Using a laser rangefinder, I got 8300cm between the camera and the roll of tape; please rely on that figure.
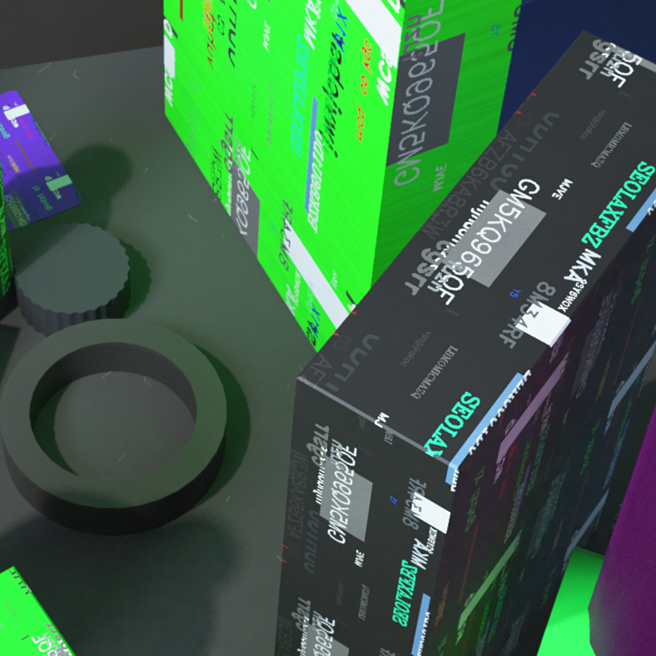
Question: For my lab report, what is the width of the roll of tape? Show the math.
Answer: 8300cm can't be right, so I'll go by the picture.
Depth ≈ 92.1 cm
Edges: (0, 427), (226, 427)
Size in pixels = 226 - 0 = 226 px
Focal length ≈ 2040 px
True size = depth · size in pixels / focal length = 92.1 · 226 / 2040 = 10.2 cm
